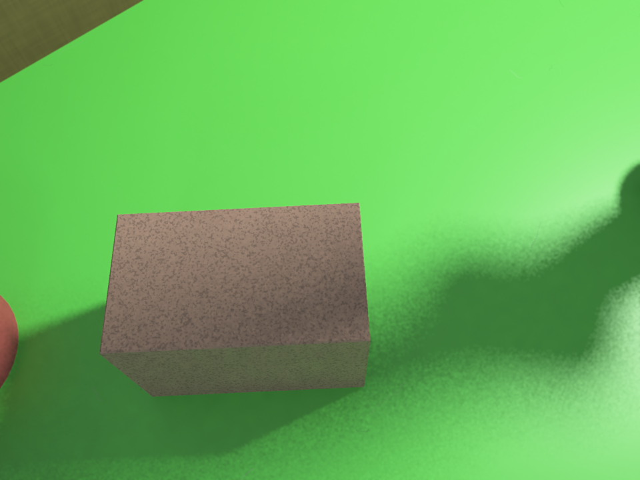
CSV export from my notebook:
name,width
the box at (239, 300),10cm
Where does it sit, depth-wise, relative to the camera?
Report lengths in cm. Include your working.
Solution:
Actual span ≈ 10.0 cm (given)
Edge pixels: (105, 306), (366, 294)
Span in the image = √((366 − 105)² + (306 − 294)²) = 261 px
Focal length ≈ 610 px
Distance from the camera = focal length × actual span / span in the image = 610 × 10.0 / 261 = 23.4 cm
